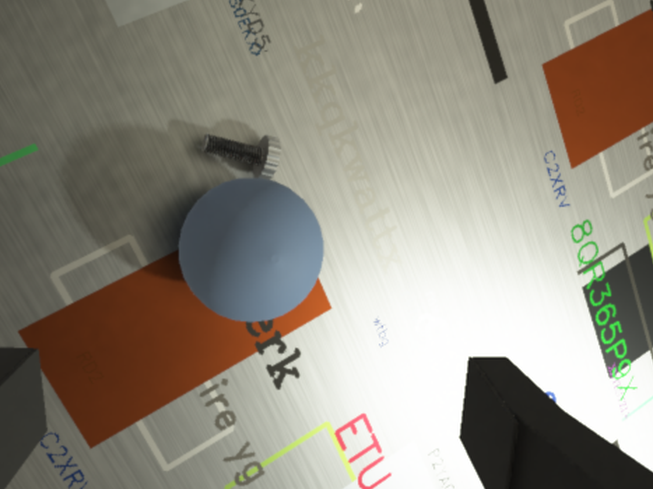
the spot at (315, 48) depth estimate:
8 in.
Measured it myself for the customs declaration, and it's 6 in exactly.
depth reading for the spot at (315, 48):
6 in.
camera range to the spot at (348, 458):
7 in.
